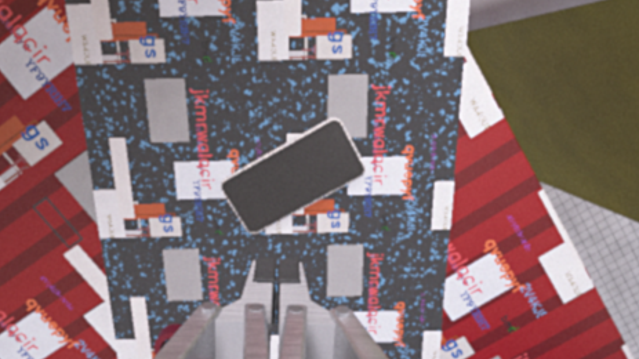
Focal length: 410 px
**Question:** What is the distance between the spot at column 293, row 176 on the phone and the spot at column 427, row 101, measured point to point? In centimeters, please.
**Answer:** The Euclidean distance from the spot at column 293, row 176 on the phone to the spot at column 427, row 101 measures 17 centimeters.

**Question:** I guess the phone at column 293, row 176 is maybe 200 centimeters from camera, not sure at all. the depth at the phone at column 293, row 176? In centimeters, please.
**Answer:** The z-distance from the camera to the phone at column 293, row 176 is 46 centimeters.

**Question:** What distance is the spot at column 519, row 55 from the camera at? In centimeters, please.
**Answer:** Along the camera's viewing axis, the spot at column 519, row 55 is 95 centimeters out.

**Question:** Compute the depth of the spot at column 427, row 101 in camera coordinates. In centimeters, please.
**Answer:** Seen from the camera, the spot at column 427, row 101 lies at a depth of 46 centimeters.

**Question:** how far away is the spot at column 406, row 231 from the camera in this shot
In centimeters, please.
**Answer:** Measured from the camera, the spot at column 406, row 231 is 50 centimeters away.

